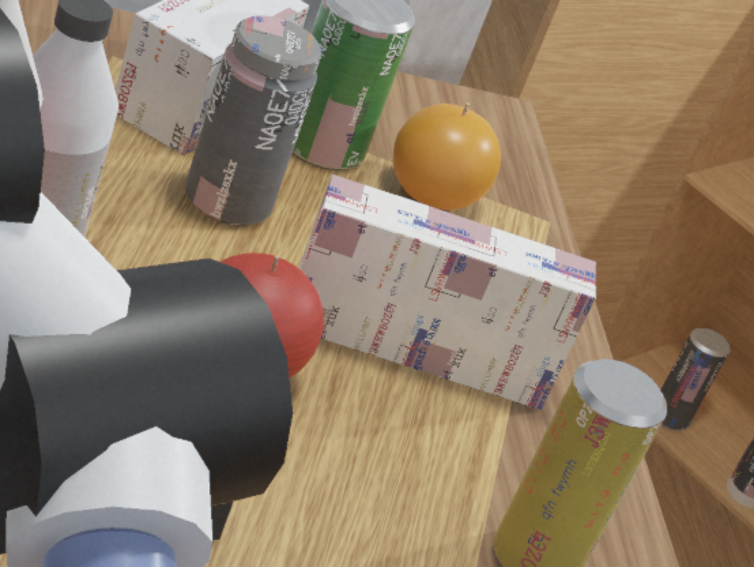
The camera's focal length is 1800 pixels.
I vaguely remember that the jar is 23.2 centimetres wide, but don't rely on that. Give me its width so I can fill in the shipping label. 6.1 centimetres.
